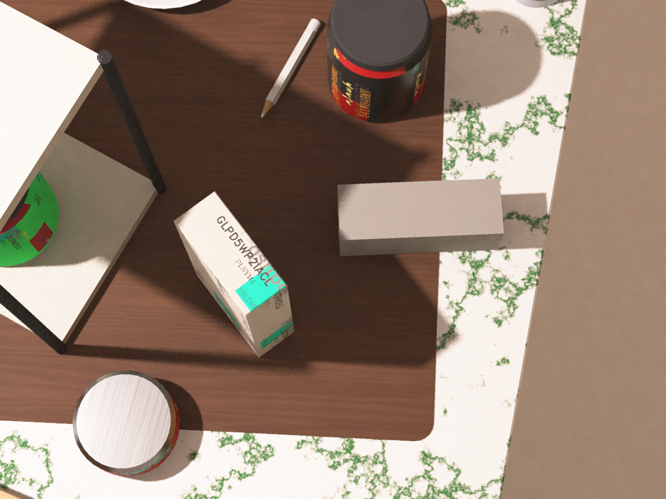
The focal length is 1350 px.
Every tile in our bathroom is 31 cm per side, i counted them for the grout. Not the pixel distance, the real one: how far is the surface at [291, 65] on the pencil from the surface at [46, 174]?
23.7 cm
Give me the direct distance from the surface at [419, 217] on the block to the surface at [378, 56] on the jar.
14 cm
